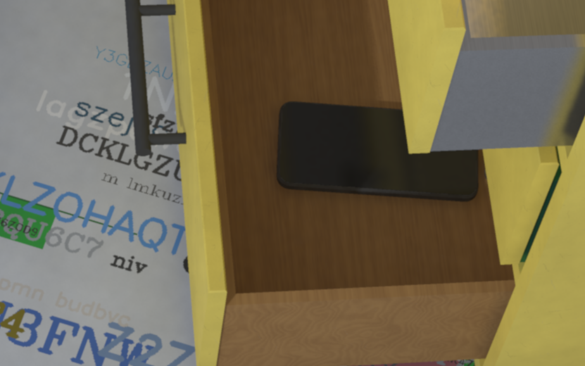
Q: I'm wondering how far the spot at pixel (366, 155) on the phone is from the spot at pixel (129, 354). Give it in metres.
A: 0.2 m
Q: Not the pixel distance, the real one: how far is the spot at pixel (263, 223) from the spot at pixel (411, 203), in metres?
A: 0.1 m
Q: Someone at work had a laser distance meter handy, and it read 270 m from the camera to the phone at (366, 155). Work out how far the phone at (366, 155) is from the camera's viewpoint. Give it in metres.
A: I think there's been a mix-up: it looks like 1.6 m, not 270 m.
